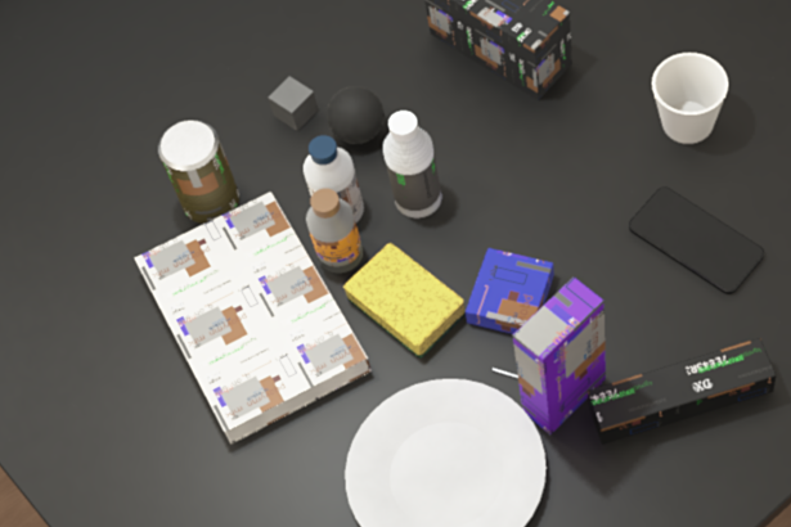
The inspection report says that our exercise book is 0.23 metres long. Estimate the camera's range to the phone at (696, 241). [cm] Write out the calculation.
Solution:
Real span ≈ 14.4 cm
Edge pixels: (644, 205), (748, 274)
Span in the image = √((748 - 644)² + (274 - 205)²) = 125 px
Focal length ≈ 1660 px
Depth = focal length × real span / span in the image = 1660 × 14.4 / 125 = 191.2 cm
